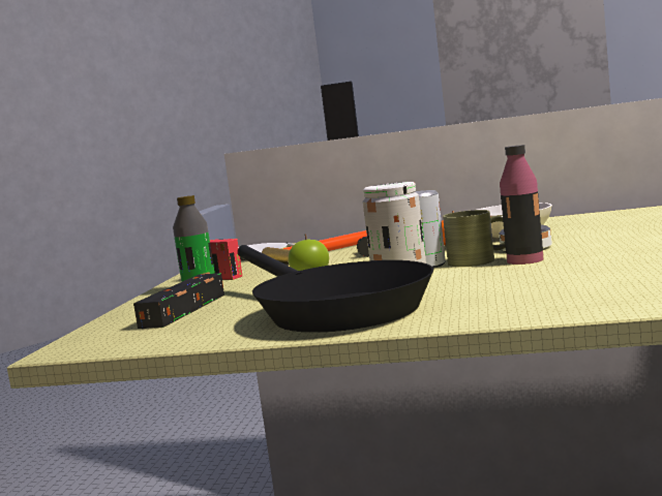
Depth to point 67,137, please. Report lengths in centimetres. 444.8cm
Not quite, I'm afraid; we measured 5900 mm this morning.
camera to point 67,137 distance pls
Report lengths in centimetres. 590cm
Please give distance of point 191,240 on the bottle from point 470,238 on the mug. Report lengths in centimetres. 61.1cm
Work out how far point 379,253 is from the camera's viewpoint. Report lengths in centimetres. 154.6cm
